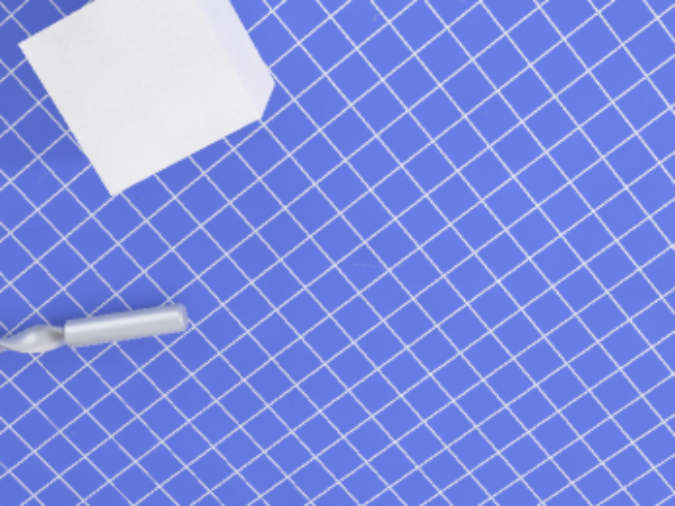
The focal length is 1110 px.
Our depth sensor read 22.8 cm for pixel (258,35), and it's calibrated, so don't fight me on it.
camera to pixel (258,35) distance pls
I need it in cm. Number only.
22.8
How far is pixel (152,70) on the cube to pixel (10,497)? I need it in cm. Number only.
12.3
